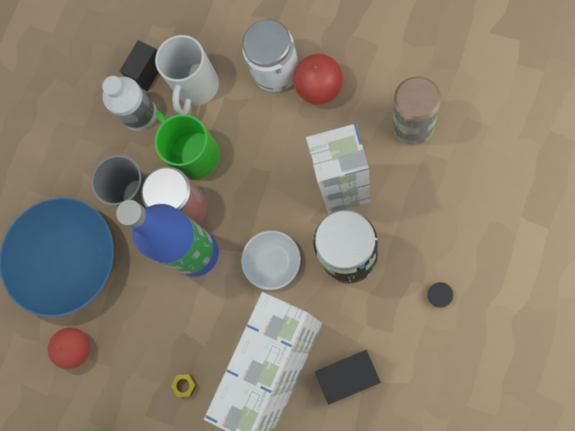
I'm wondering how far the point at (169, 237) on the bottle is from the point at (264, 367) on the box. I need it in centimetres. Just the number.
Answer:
20.6
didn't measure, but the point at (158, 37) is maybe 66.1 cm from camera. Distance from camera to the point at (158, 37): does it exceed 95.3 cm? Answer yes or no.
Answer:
yes
